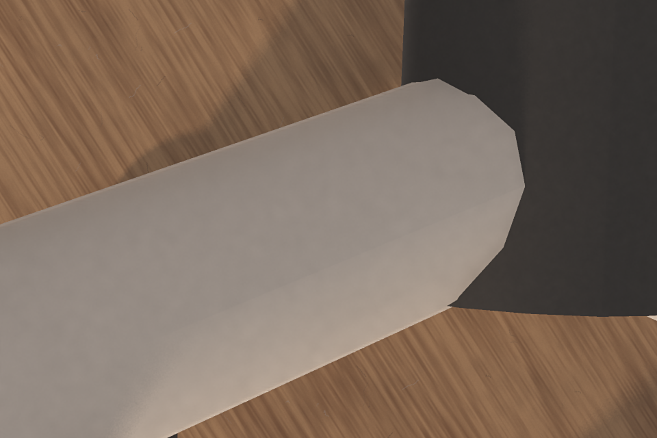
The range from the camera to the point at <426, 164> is 25.9 cm.
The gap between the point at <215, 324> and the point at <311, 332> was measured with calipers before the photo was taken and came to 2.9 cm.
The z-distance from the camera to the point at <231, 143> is 60.4 cm.
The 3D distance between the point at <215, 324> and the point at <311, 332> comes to 2.9 cm.
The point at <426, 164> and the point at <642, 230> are 7.2 cm apart.
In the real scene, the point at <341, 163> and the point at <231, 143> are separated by 35.5 cm, point to point.
